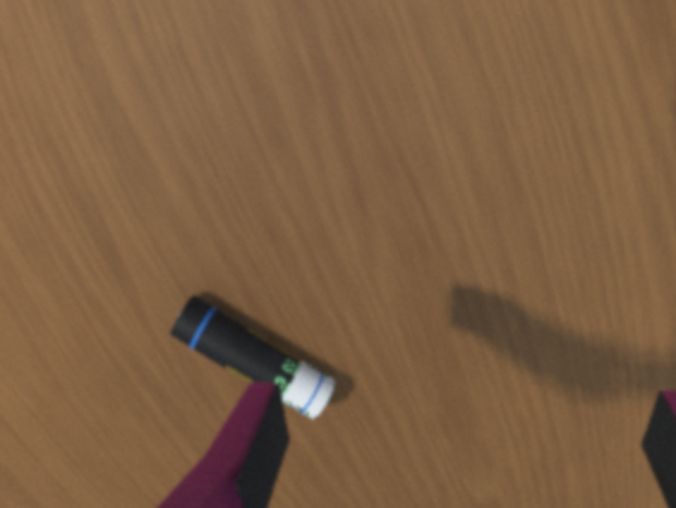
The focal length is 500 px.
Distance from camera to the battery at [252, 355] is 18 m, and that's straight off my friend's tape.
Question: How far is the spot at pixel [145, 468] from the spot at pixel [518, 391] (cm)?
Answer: About 20.5 cm.

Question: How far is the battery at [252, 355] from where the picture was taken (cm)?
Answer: 18 m can't be right. It looks like about 18.3 cm.

